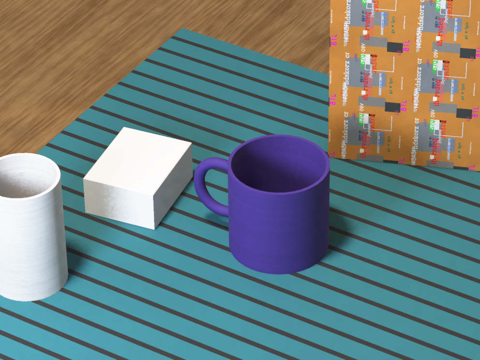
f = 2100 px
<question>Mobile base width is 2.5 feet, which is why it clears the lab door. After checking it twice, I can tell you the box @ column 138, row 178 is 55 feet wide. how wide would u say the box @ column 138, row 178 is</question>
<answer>It looks closer to 0.3 feet, so I'd double-check that 55 feet.</answer>
